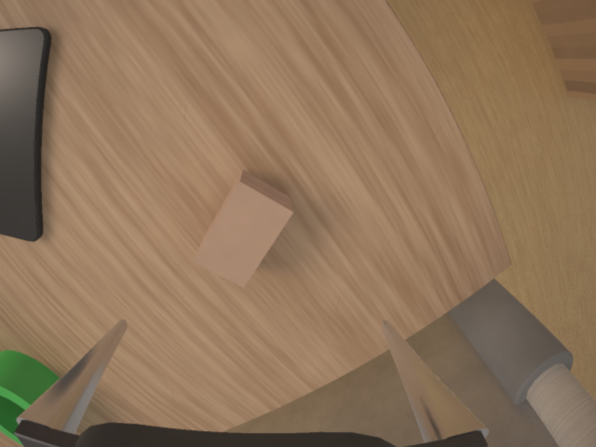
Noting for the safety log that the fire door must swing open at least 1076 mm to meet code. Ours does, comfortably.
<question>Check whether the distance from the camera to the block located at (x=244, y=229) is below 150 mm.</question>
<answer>no</answer>
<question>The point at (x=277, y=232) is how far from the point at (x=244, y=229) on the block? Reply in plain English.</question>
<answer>The 3D distance between the point at (x=244, y=229) on the block and the point at (x=277, y=232) comes to 19 mm.</answer>
